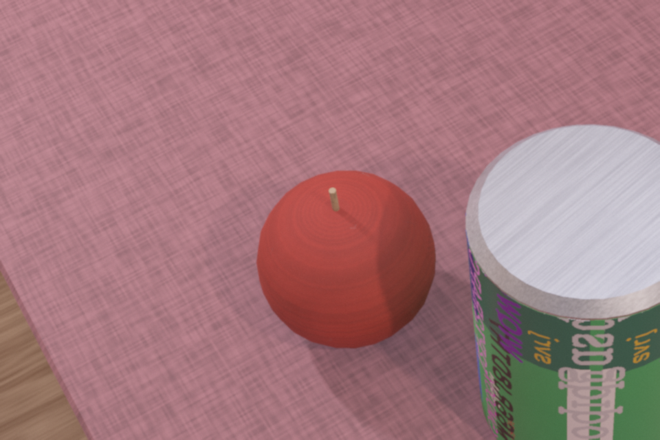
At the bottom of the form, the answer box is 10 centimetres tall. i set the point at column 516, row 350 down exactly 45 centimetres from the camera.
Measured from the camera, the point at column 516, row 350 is 45 centimetres away.
